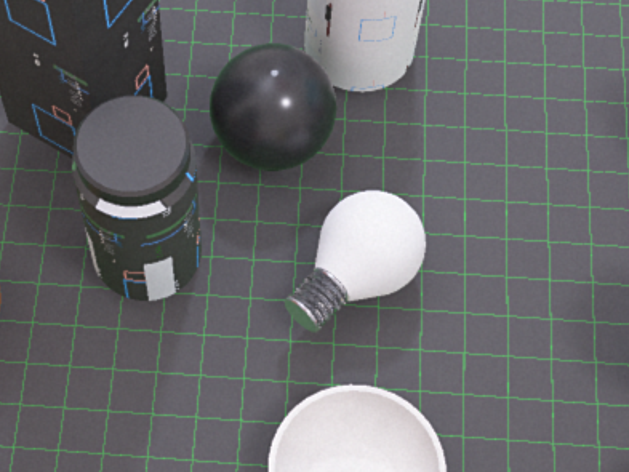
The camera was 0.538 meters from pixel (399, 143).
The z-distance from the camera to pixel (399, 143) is 0.538 meters.
